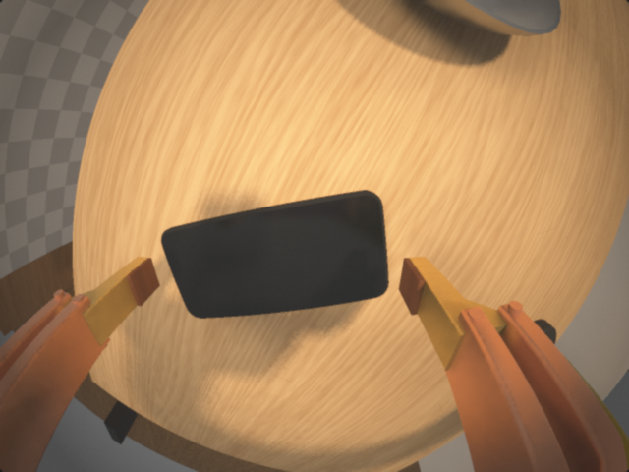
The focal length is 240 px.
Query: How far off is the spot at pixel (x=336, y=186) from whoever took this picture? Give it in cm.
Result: 13.4 centimetres
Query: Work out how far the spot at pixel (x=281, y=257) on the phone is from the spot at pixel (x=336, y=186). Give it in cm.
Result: 5.1 centimetres
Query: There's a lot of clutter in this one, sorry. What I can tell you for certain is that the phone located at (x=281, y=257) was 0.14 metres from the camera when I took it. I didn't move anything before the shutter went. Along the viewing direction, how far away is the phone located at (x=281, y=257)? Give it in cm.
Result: 14 centimetres
